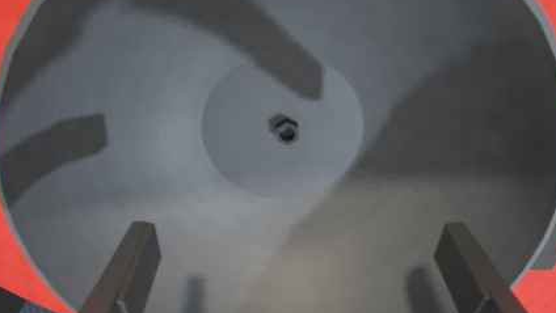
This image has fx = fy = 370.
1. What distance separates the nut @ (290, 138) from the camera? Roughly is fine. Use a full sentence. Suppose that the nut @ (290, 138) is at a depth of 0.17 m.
Measured from the camera, the nut @ (290, 138) is 0.17 m away.
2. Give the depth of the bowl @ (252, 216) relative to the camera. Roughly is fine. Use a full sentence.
Seen from the camera, the bowl @ (252, 216) lies at a depth of 0.19 m.
